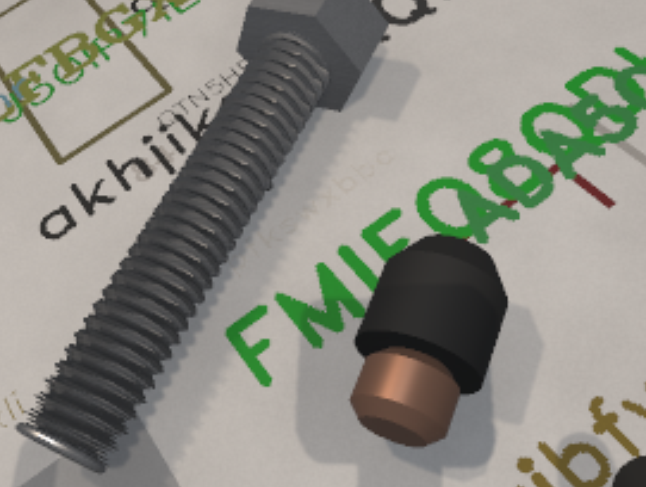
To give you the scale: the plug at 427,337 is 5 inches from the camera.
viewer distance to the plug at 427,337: 5 inches
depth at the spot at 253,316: 7 inches
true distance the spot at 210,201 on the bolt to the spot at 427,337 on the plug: 2 inches
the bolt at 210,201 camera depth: 6 inches
